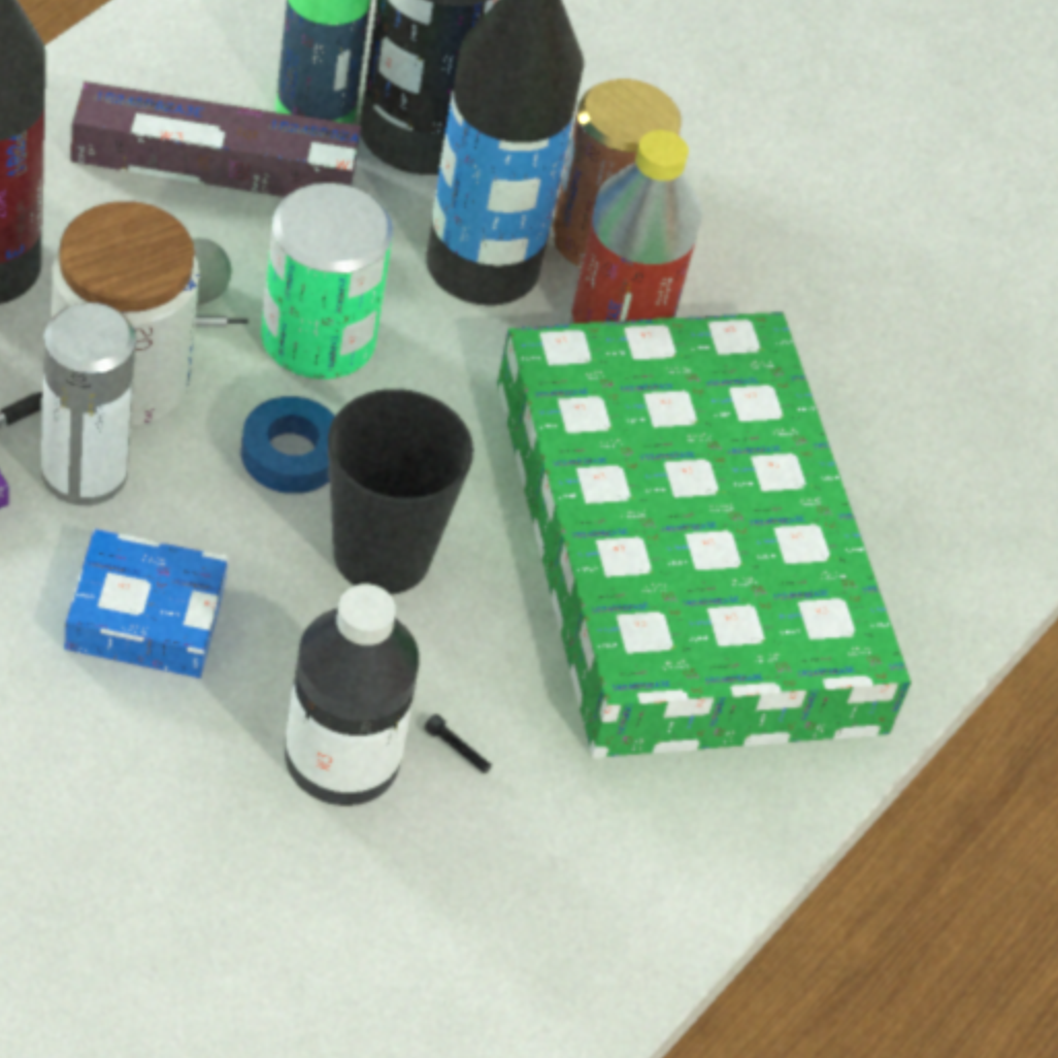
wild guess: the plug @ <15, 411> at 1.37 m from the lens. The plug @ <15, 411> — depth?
roughly 1.82 m
